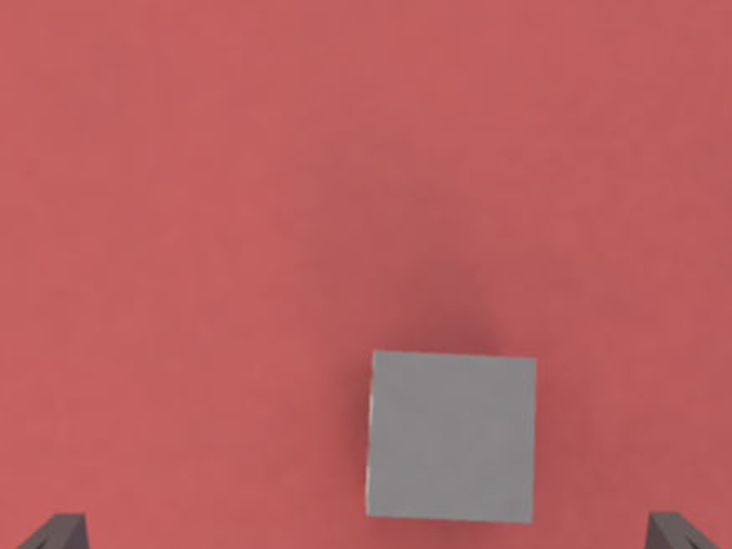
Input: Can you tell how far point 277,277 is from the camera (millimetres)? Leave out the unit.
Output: 271
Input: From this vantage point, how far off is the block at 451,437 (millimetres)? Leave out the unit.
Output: 219
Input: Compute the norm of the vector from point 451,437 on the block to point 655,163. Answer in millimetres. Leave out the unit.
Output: 127
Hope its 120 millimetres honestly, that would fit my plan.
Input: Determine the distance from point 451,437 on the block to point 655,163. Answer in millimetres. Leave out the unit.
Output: 127
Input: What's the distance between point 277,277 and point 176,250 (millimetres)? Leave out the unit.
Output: 35
